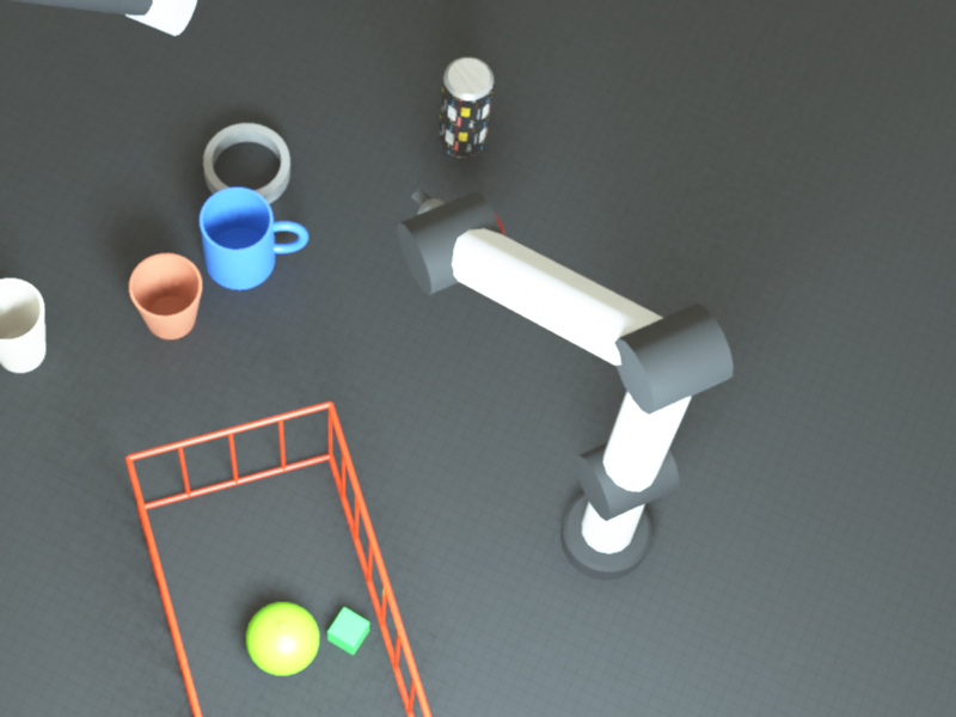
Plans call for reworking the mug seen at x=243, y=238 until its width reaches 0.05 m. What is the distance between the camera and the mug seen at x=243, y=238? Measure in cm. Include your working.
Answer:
Actual size ≈ 9.1 cm
Edge pixels: (206, 265), (270, 210)
Size in pixels = sqrt((270 - 206)^2 + (265 - 210)^2) = 84 px
Focal length ≈ 2160 px
Depth = focal length * actual size / size in pixels = 2160 * 9.1 / 84 = 234.0 cm
